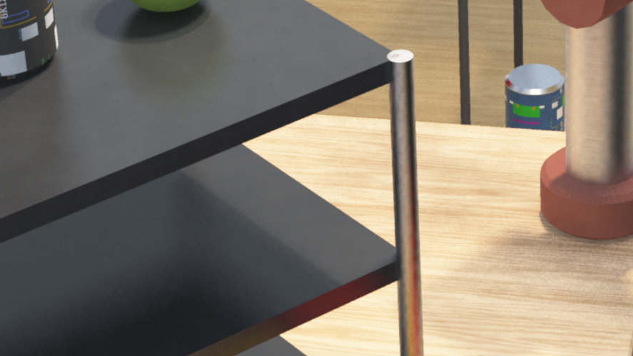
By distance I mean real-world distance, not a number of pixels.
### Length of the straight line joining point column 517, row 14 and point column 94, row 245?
1.53 m.

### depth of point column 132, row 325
1.43 m.

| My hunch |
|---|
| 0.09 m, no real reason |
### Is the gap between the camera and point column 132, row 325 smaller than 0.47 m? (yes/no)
No.

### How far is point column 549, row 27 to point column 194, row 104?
2.5 m.

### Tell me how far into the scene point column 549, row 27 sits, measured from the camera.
3.84 m.

